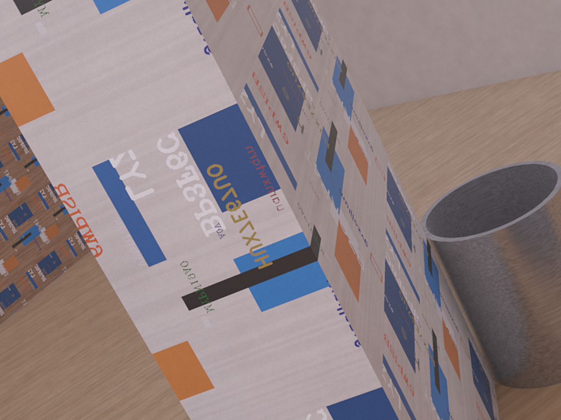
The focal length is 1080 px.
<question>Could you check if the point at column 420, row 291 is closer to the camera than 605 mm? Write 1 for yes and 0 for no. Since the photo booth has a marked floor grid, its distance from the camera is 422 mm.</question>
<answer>1.</answer>
